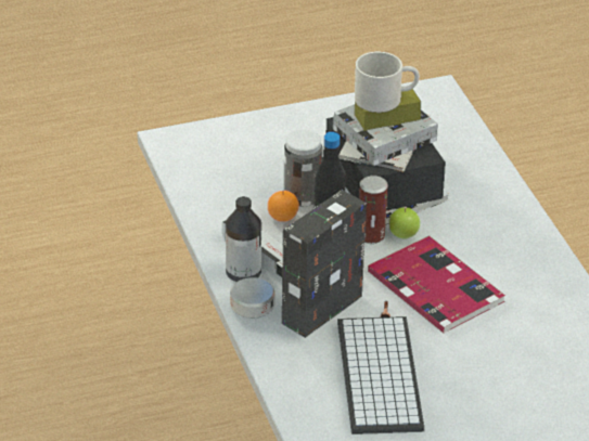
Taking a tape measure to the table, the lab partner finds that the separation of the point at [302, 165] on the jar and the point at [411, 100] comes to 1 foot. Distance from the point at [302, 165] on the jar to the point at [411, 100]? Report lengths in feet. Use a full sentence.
Measured in 3D, the distance from the point at [302, 165] on the jar to the point at [411, 100] is 1 foot.
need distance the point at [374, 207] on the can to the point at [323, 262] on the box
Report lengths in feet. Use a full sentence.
Measured point to point, the point at [374, 207] on the can and the point at [323, 262] on the box are 1.1 feet apart.
